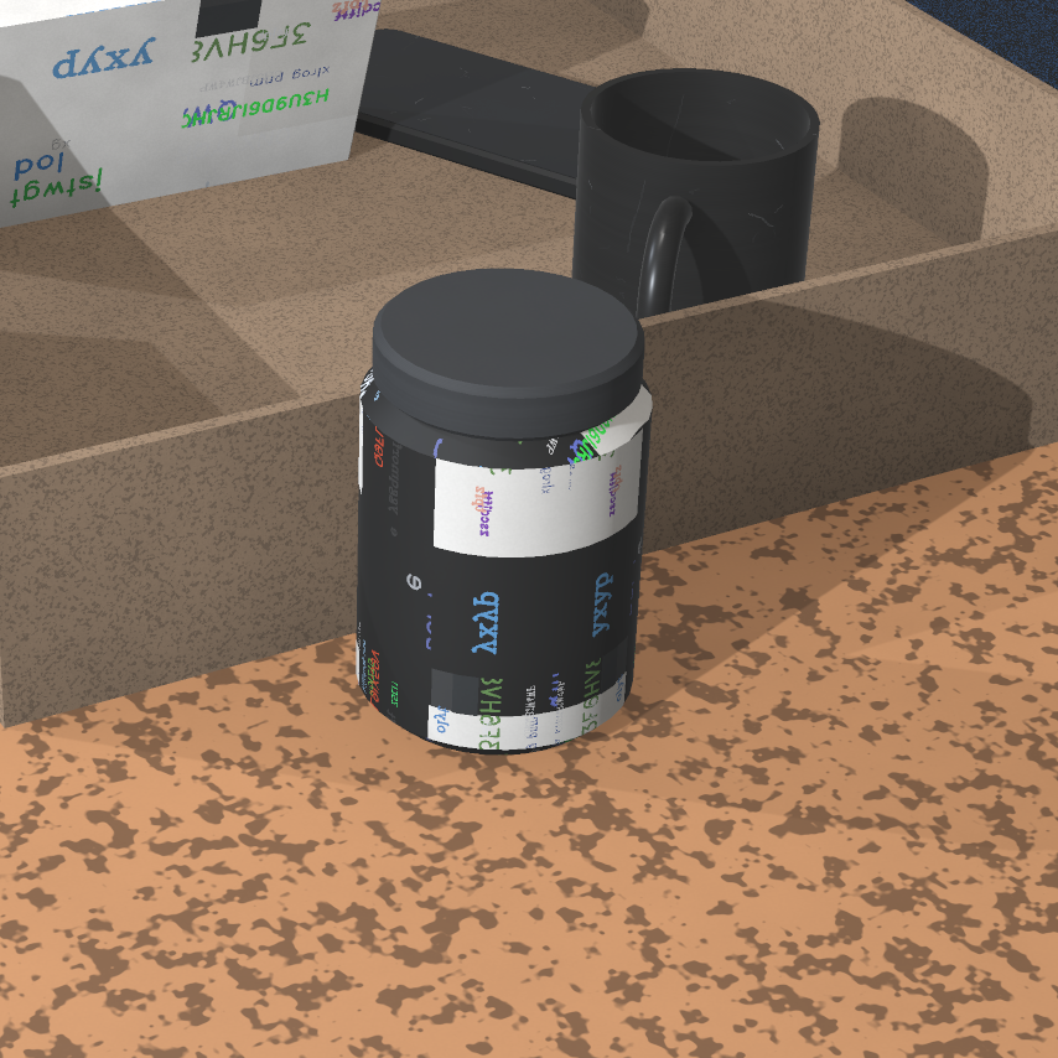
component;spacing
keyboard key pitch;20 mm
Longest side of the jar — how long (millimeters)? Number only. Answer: 125
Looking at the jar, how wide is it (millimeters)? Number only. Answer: 72
